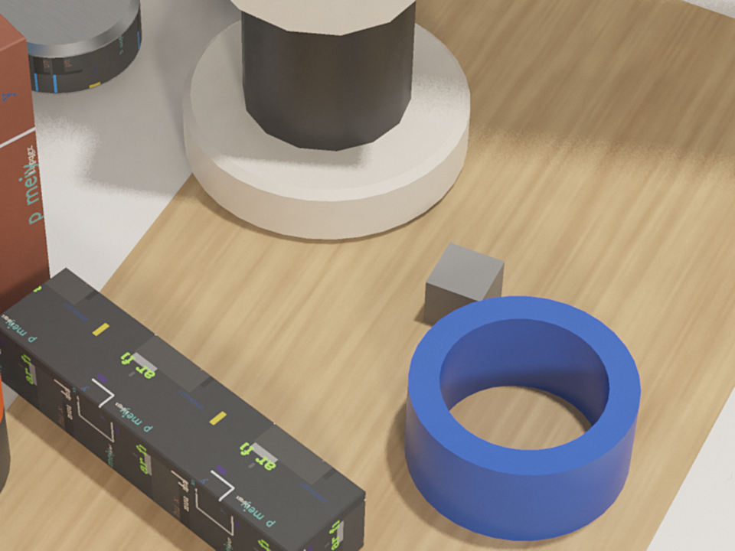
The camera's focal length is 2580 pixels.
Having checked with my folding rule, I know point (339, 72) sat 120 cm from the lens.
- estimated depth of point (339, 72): 120 cm
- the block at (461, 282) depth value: 119.2 cm
